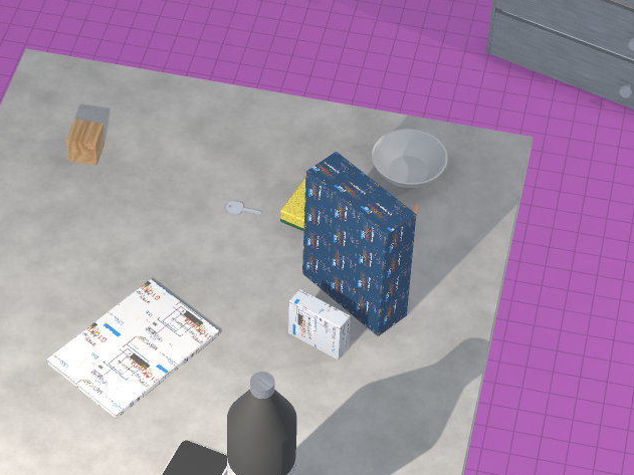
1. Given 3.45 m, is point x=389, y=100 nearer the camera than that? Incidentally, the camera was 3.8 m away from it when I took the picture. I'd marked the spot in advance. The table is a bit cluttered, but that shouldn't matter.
no
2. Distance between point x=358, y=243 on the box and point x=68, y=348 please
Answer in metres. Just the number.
0.37
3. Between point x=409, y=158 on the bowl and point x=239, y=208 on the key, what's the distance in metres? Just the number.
0.24
